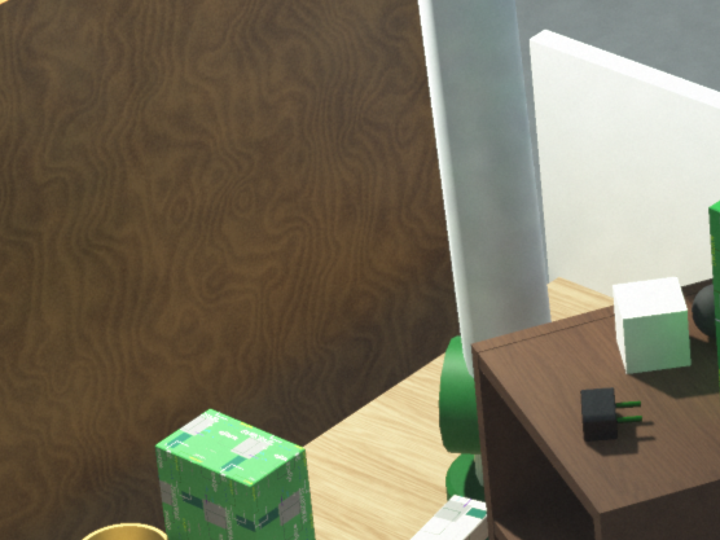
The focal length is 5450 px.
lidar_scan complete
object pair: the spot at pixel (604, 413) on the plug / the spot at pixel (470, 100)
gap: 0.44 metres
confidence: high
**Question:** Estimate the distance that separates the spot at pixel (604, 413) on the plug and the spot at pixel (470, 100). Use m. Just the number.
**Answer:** 0.44

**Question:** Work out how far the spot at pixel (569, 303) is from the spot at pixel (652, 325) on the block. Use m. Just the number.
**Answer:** 0.91

